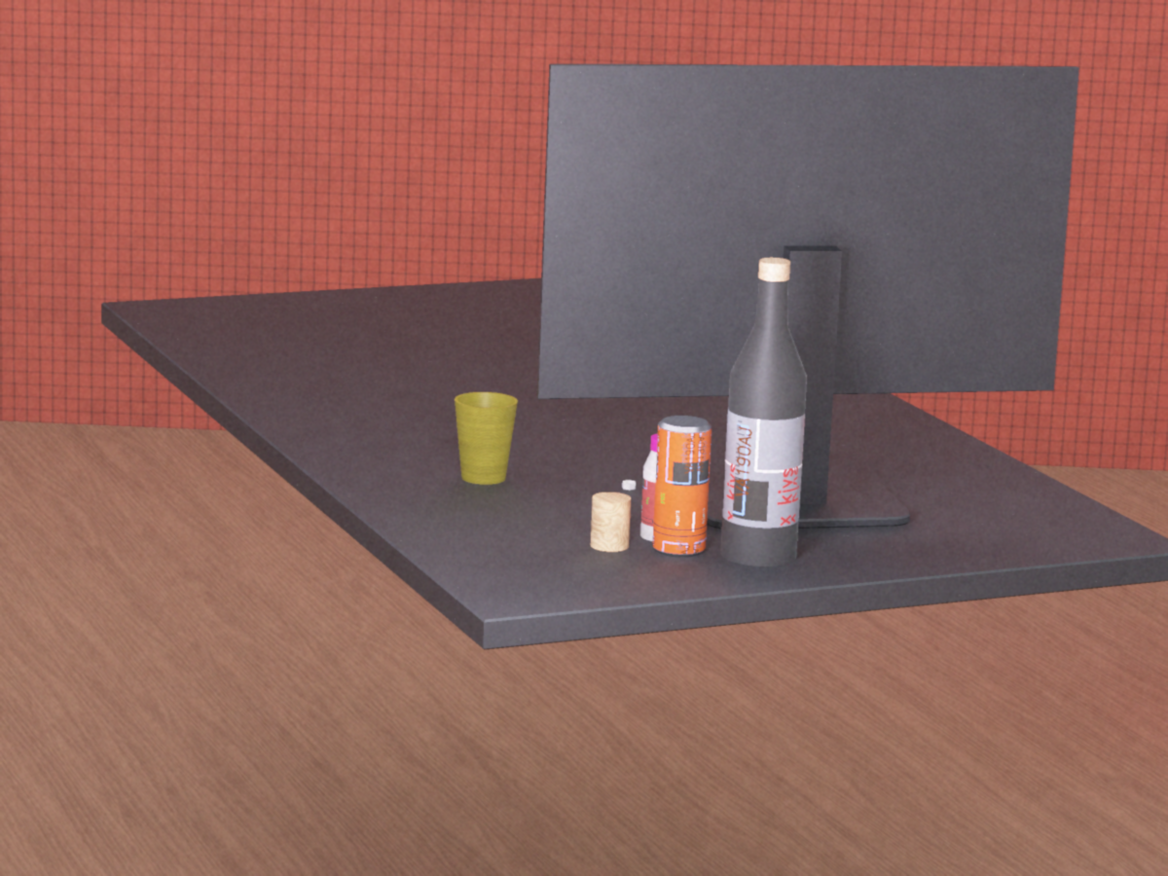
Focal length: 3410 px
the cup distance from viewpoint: 360cm.
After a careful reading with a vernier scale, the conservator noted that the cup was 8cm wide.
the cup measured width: 8cm.
